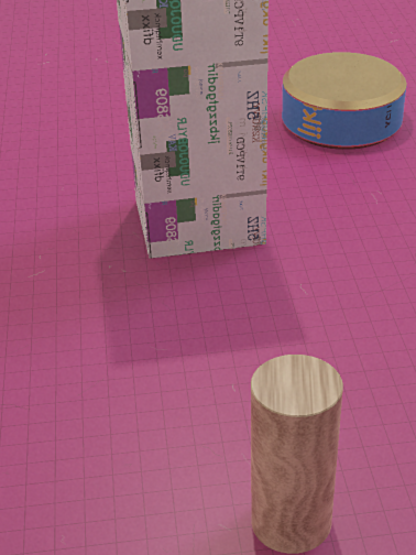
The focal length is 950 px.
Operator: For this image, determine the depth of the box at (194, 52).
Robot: About 48.8 cm.
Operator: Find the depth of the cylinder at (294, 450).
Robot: That's 34.5 cm.
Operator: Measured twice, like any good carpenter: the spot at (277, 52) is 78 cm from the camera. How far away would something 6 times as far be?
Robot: Going by the figure you gave, it's 468 cm.
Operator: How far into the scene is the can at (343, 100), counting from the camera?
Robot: The camera is 63.1 cm from the can at (343, 100).
